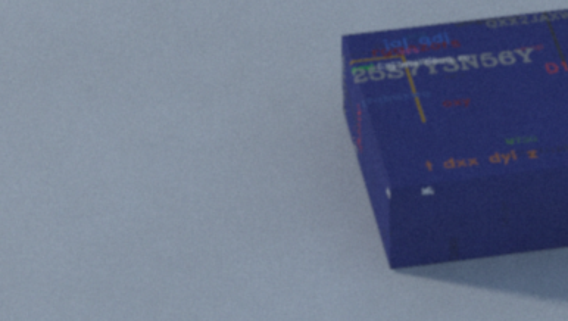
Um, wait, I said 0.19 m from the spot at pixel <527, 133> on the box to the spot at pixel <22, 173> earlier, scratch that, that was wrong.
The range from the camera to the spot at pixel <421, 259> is 0.9 m.
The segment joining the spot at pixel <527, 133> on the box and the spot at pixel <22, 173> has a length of 0.14 m.
